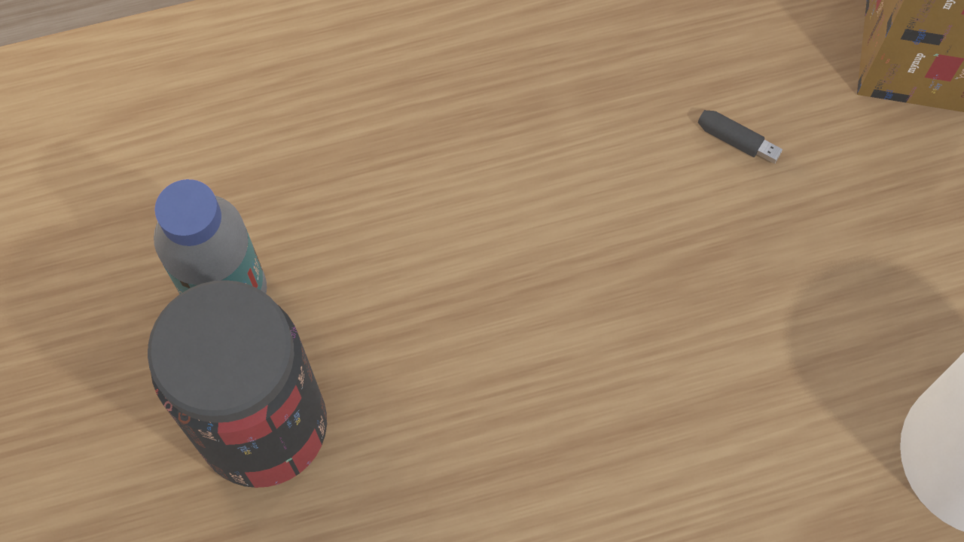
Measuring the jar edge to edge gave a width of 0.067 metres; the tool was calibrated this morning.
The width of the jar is 0.067 metres.
